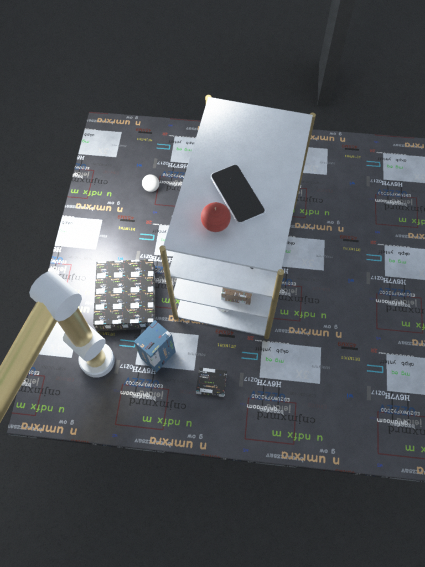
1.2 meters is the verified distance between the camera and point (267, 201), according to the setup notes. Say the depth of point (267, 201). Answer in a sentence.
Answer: The depth of point (267, 201) is 1.2 meters.
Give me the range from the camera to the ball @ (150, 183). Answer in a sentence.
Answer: Relative to the camera, the ball @ (150, 183) sits at a depth of 1.63 meters.
